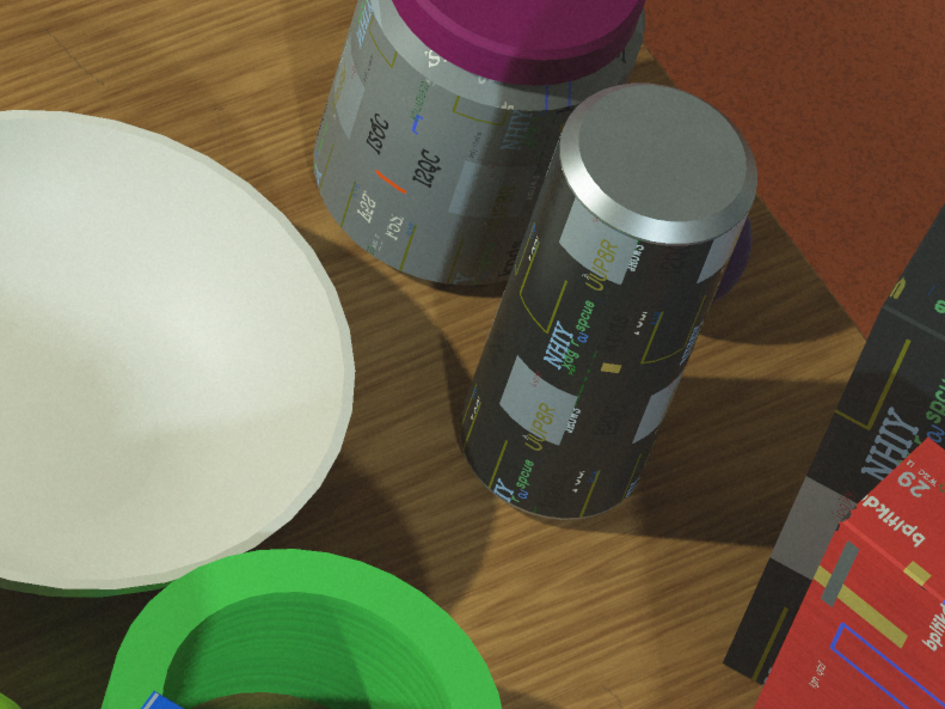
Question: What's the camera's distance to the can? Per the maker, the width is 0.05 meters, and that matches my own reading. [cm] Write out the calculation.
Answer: True size: about 5.0 cm (as stated)
Opposite edges: (514, 265), (696, 338)
Apparent size = sqrt((696 - 514)^2 + (338 - 265)^2) = 196 px
Focal length: about 5690 px
Distance from the camera = focal length * true size / apparent size = 5690 * 5.0 / 196 = 145.2 cm
